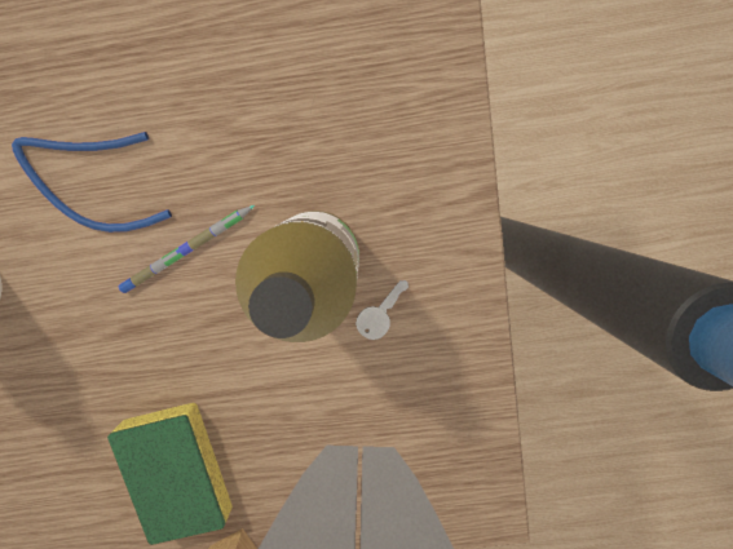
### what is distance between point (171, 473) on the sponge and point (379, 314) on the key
roughly 21.6 centimetres

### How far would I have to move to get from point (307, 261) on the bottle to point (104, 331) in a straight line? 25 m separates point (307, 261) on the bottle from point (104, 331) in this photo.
That 25 m doesn't fit this picture. I'd estimate 25.4 centimetres.

